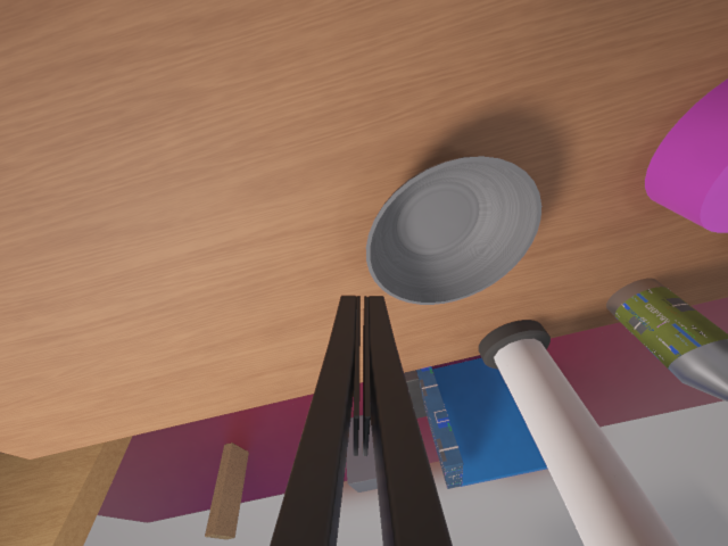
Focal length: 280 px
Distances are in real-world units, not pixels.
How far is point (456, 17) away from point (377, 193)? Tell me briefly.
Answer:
Somewhere around 11 cm.
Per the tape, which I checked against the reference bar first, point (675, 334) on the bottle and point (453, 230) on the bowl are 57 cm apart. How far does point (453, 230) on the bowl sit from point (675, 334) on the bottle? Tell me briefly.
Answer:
Straight line: 57 cm.
